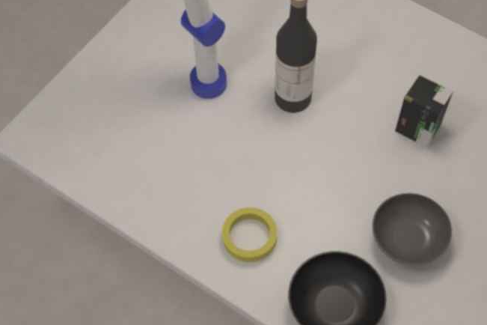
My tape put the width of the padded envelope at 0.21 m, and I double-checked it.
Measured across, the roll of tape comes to 0.1 m.
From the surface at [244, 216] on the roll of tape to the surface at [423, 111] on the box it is 0.4 m.
